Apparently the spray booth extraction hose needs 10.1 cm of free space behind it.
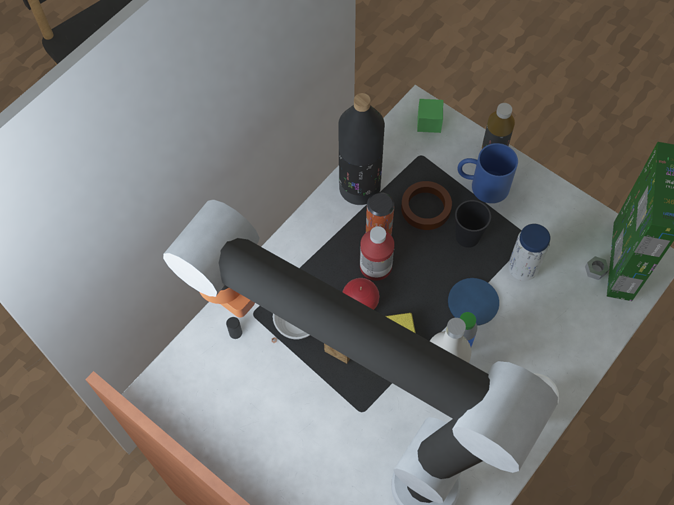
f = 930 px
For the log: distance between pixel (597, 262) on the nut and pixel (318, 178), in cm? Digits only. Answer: 85.3
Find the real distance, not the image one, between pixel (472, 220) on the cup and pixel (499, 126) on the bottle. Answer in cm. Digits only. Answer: 20.1
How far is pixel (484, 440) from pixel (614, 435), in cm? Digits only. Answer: 156.4
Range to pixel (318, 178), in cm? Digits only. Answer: 245.9
